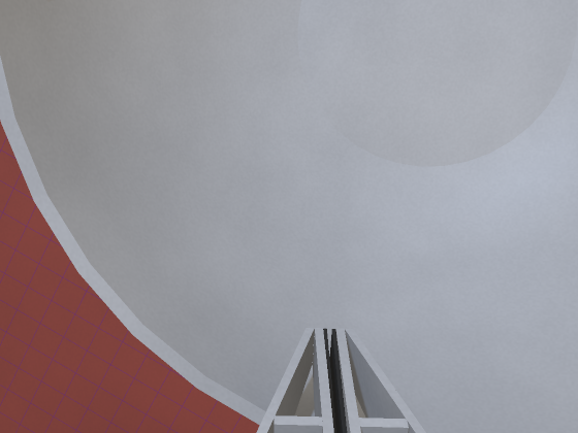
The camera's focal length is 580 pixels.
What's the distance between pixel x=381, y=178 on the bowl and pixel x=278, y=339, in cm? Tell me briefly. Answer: Straight-line distance, pixel x=381, y=178 on the bowl to pixel x=278, y=339: 5.9 cm.
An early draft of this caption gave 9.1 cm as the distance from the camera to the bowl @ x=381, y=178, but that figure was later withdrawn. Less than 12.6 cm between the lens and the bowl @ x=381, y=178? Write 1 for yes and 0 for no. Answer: 0
